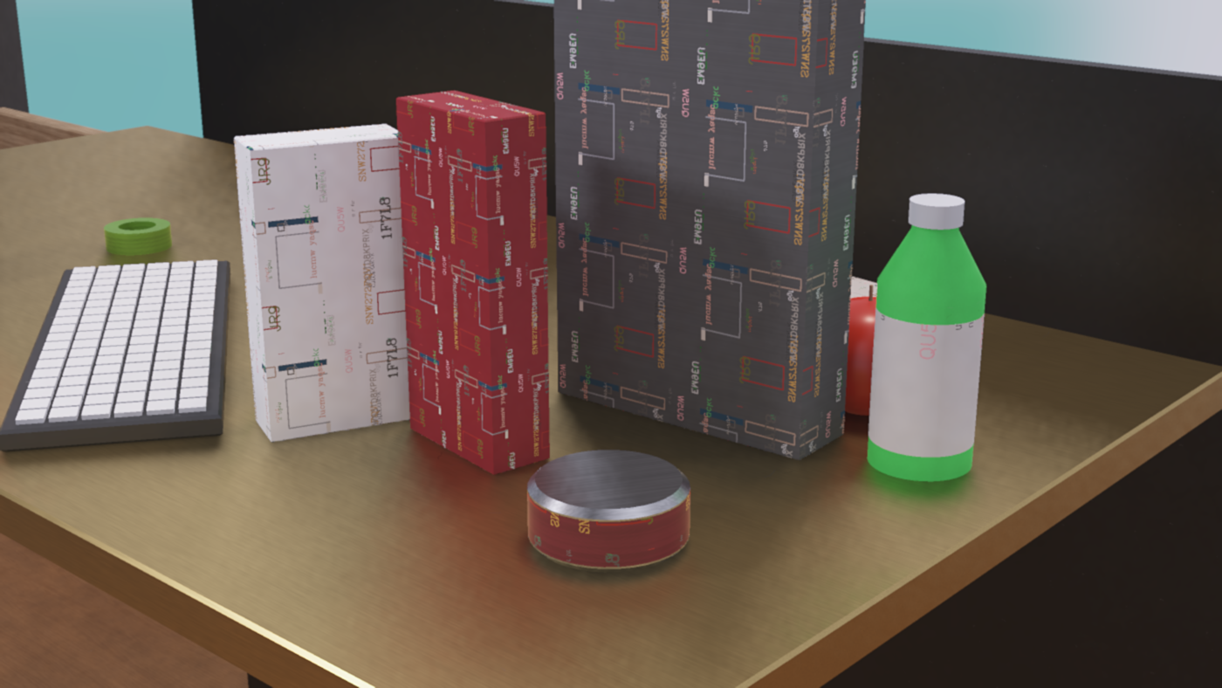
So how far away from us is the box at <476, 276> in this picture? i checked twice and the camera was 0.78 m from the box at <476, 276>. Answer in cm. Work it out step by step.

Depth ≈ 78.0 cm (given)
There's nothing to calculate: the depth is 78.0 cm.
